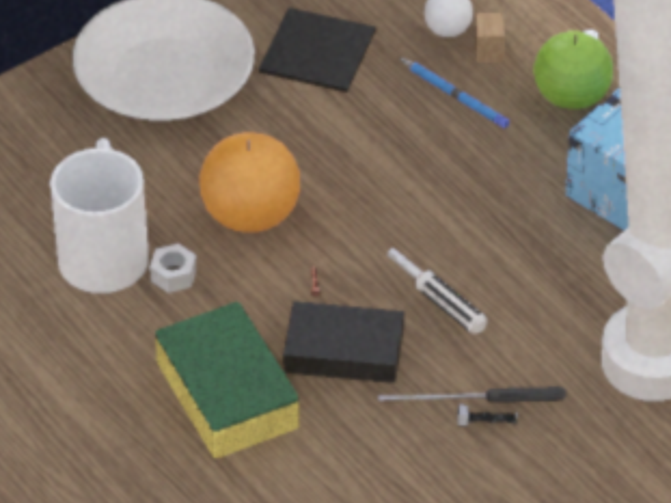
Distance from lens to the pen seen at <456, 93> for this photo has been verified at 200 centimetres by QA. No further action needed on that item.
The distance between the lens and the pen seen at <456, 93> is 200 centimetres.
